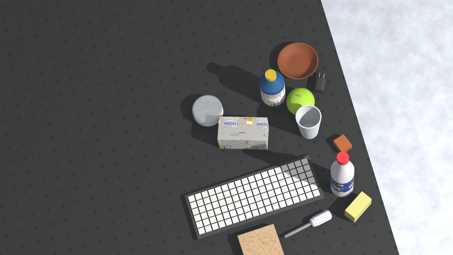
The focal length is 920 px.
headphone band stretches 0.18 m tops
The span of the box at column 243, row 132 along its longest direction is 0.14 m.
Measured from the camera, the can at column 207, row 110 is 2.57 m away.
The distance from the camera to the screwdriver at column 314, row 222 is 2.43 m.
